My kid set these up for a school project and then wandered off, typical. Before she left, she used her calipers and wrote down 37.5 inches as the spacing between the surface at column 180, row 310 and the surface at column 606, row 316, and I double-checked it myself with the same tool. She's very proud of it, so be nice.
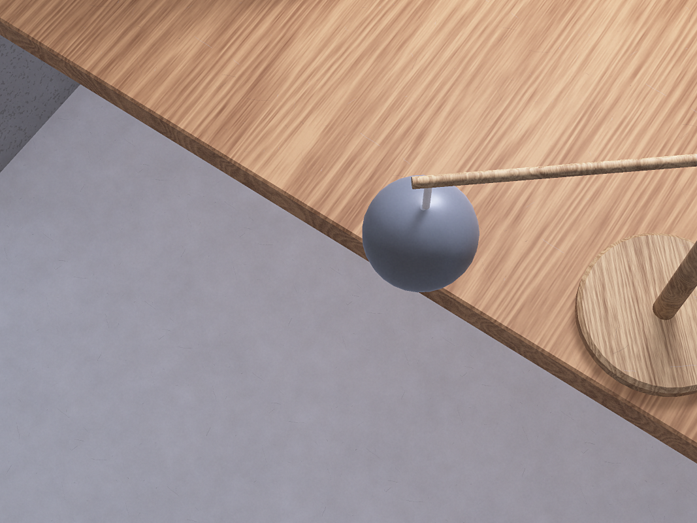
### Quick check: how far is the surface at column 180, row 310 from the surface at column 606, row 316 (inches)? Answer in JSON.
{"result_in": 37.5}

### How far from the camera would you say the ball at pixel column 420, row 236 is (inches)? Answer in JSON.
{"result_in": 20.8}

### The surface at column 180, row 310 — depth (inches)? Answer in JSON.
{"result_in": 61.5}

